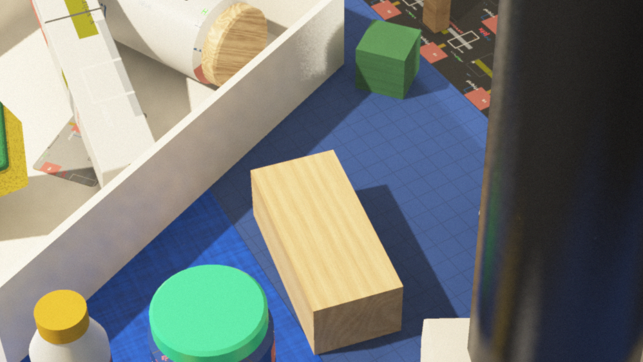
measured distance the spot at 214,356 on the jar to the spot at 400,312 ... 8.1 in
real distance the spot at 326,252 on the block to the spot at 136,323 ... 5.4 in
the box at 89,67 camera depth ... 39.1 in
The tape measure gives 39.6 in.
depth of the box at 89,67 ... 39.6 in
